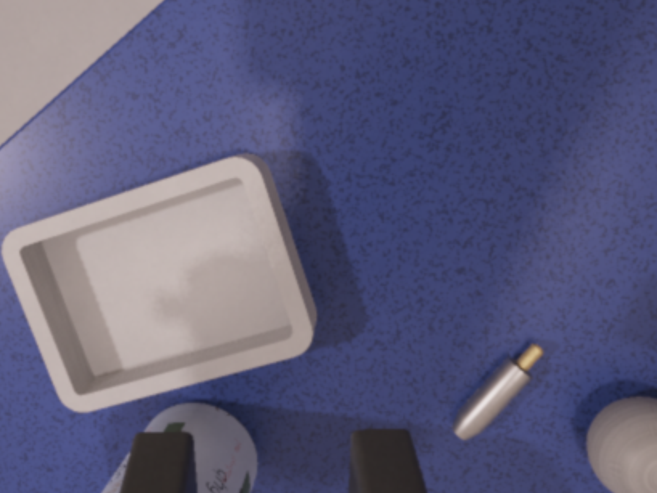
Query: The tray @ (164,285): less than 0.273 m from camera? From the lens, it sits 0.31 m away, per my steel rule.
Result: no
